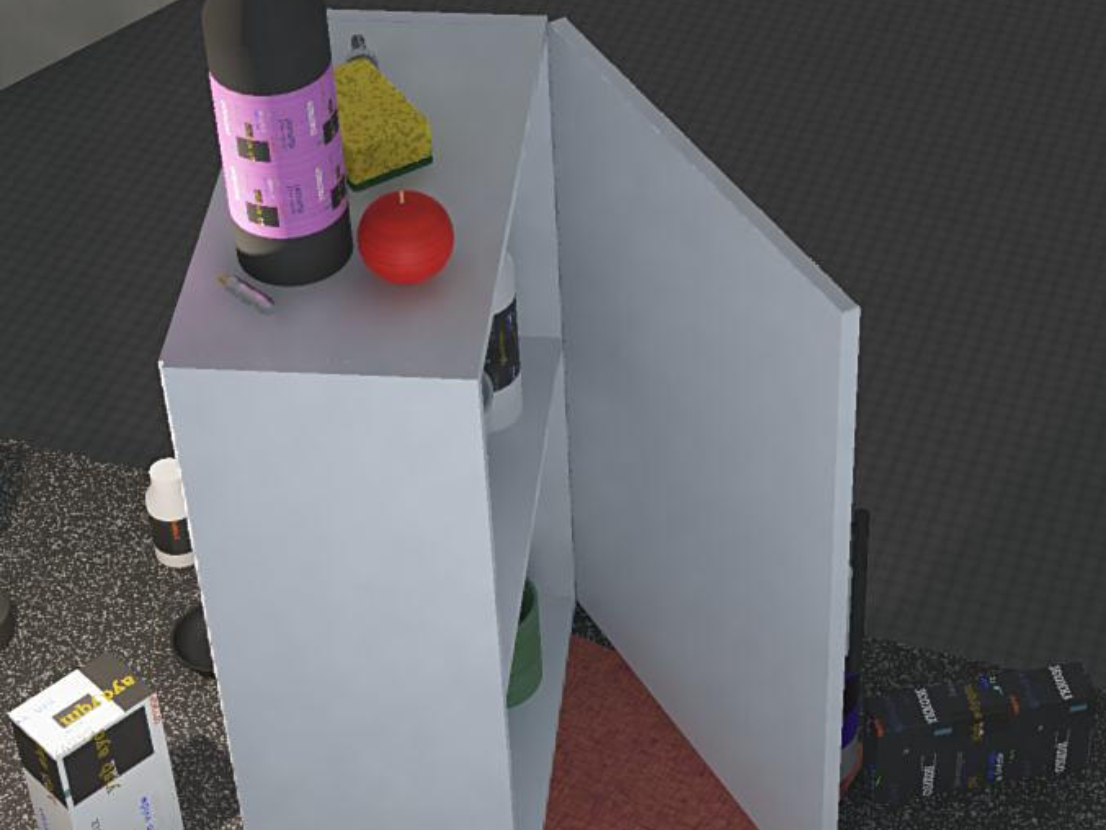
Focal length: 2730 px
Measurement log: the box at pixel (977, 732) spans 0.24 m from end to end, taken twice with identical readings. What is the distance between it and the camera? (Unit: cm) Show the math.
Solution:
True span = 24.0 cm, as given
Endpoints: (863, 752), (1094, 712)
Span in the image = √((1094 - 863)² + (752 - 712)²) = 234 px
Distance from the camera = focal length · true span / span in the image = 2730 · 24.0 / 234 = 280.0 cm
